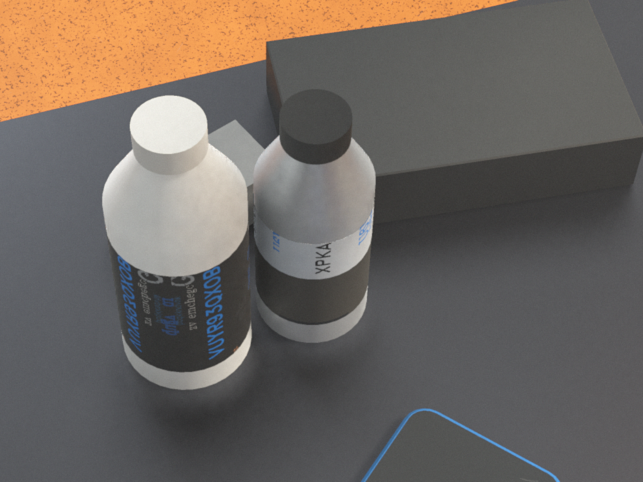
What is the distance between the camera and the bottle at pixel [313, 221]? roughly 654 millimetres
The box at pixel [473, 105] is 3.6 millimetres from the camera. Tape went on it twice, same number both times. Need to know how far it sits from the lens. That 3.6 millimetres doesn't fit this picture. I'd estimate 766 millimetres.
